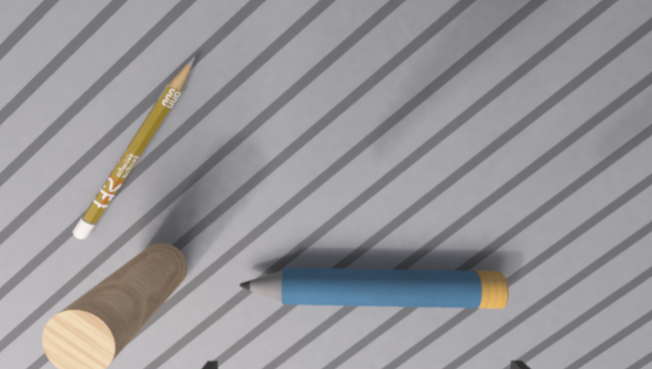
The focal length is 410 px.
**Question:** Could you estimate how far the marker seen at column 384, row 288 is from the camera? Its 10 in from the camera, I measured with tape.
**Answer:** 10 in.

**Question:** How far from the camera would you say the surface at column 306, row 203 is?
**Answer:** 11 in.

